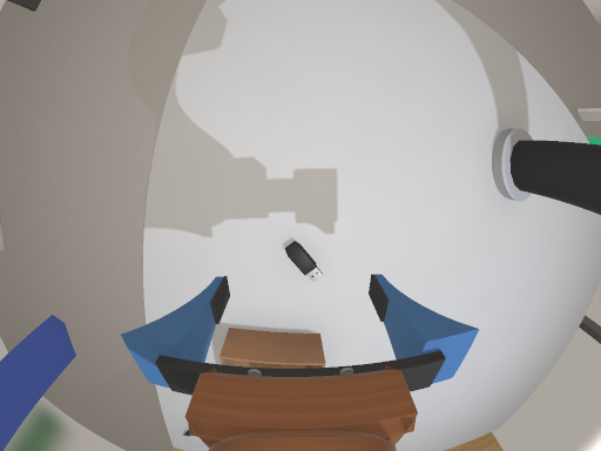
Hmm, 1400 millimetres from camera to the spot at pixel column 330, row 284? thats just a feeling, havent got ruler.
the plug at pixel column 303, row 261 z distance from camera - 217 millimetres
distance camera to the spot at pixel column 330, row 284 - 236 millimetres
